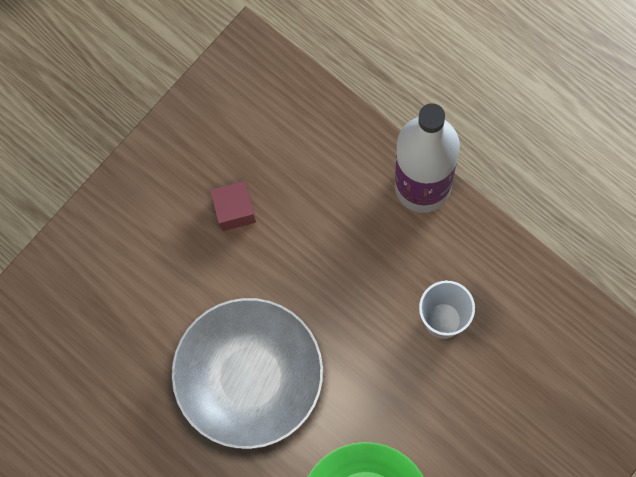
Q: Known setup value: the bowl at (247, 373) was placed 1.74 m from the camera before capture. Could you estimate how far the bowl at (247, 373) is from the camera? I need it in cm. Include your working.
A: Depth = 174.0 cm, as given
So the depth is 174.0 cm.
